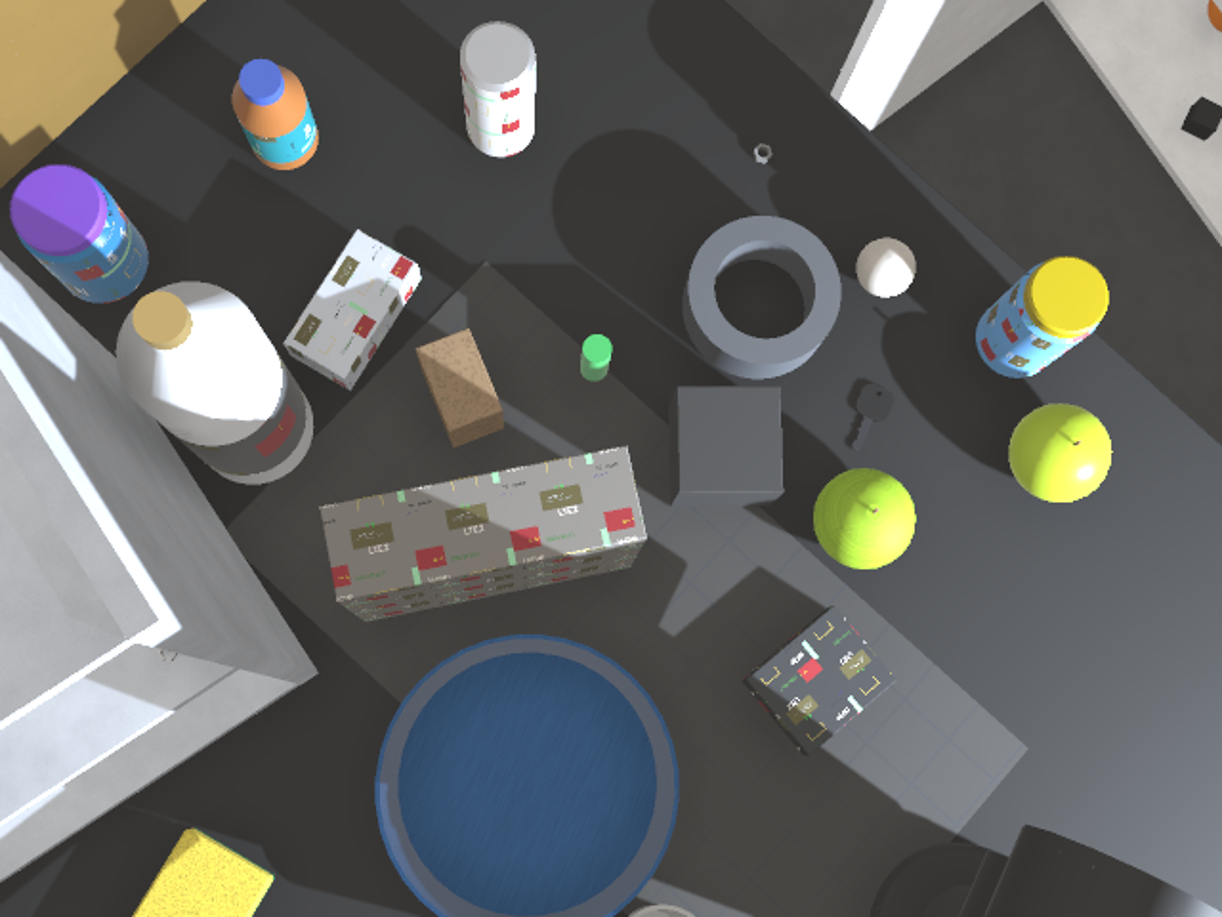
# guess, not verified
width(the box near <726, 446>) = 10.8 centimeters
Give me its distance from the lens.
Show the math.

Real span ≈ 8.0 cm
Edge pixels: (671, 446), (781, 446)
Span in the image = 781 − 671 = 110 px
Focal length ≈ 1580 px
Depth = focal length × real span / span in the image = 1580 × 8.0 / 110 = 114.9 cm
